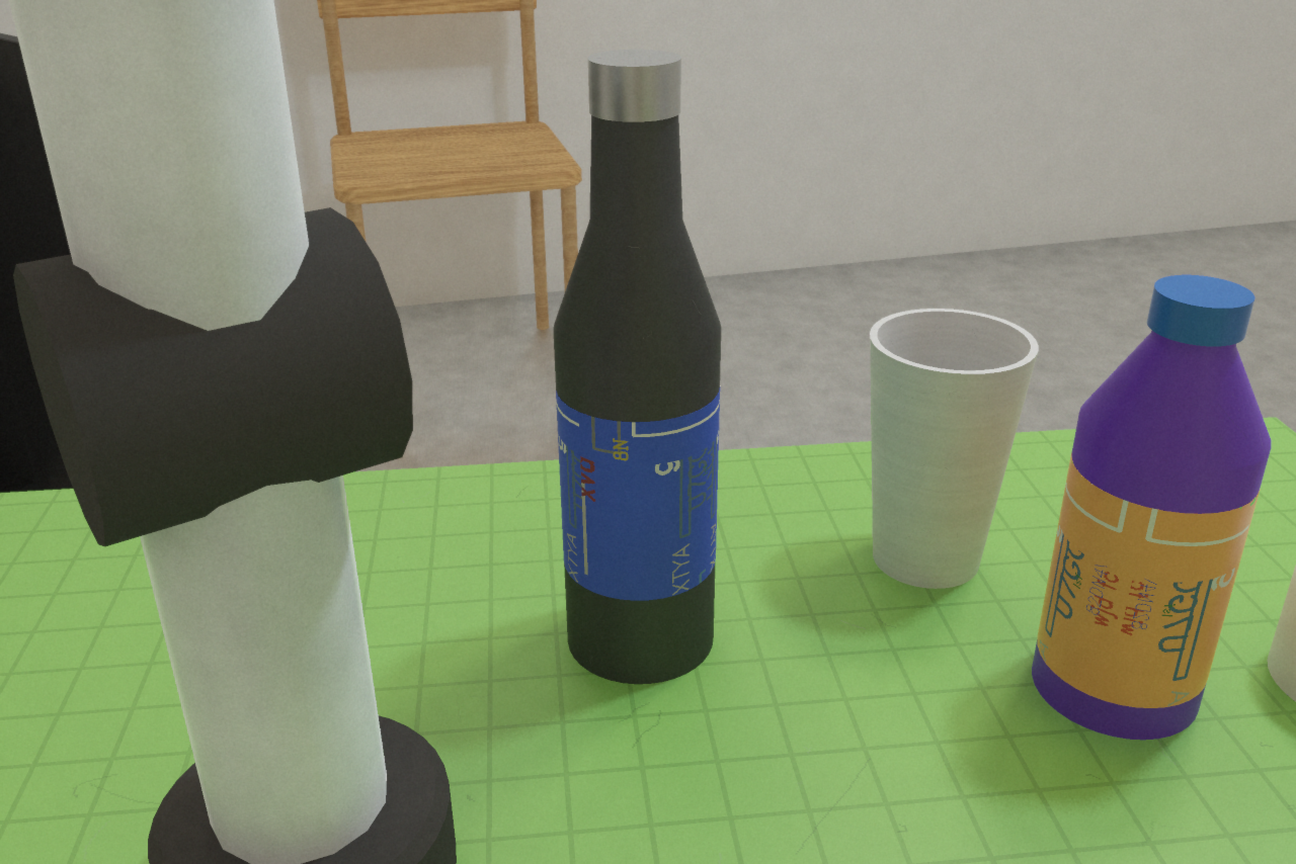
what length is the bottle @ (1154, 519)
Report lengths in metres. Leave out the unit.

0.168

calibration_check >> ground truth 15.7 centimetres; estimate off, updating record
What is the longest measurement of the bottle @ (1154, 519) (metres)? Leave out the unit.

0.157

